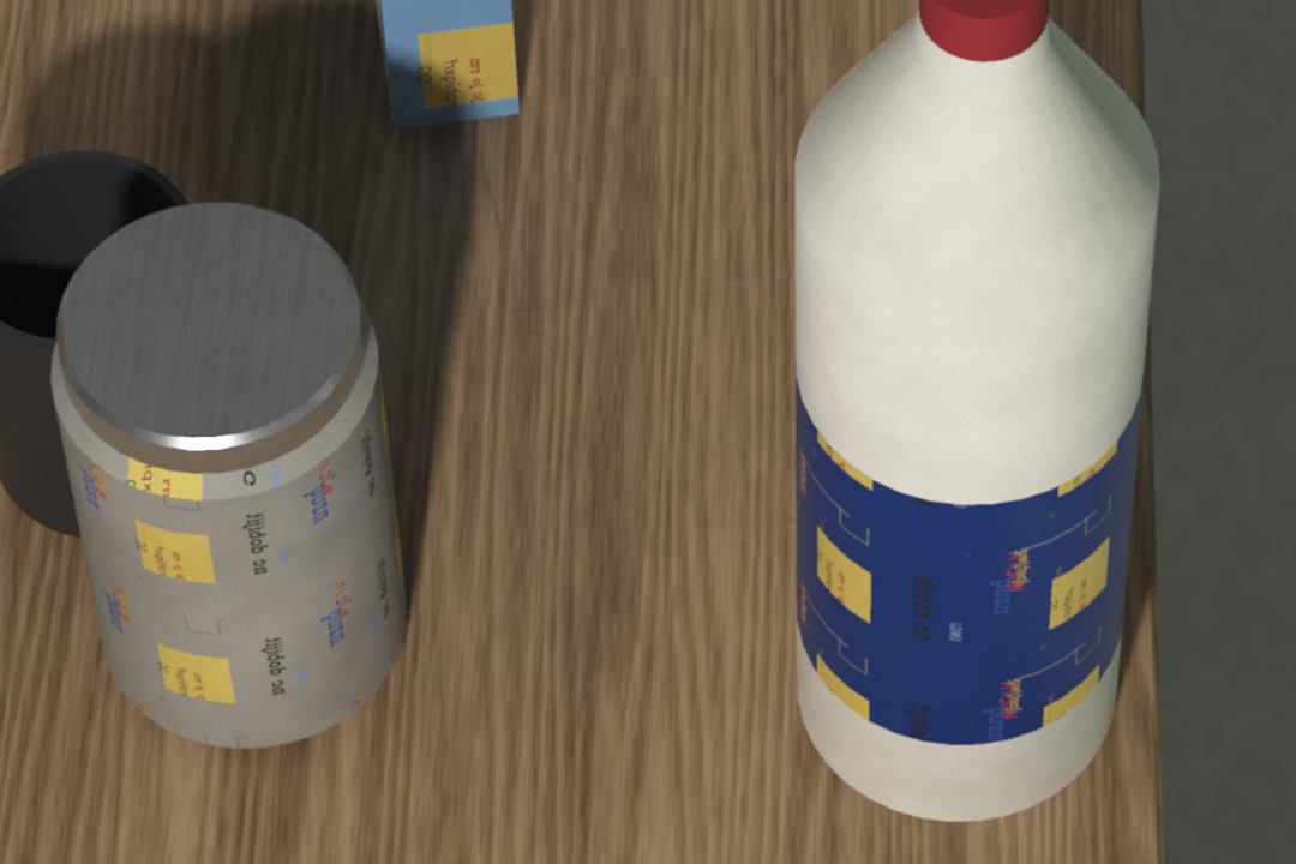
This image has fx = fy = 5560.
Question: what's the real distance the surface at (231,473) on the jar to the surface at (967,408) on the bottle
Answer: Approx. 0.2 m

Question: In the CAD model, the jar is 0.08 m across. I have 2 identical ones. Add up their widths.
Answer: 0.16 m

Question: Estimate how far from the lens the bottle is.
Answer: Approx. 1.3 m

